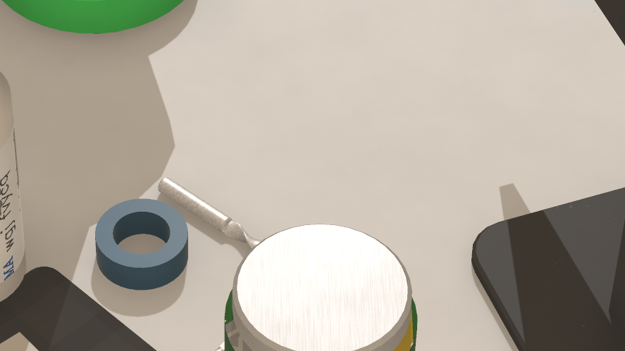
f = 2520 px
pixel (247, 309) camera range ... 108 cm
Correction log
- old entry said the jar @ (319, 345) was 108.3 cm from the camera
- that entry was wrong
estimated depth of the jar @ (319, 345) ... 106.7 cm
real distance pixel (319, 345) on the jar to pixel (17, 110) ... 47.1 cm
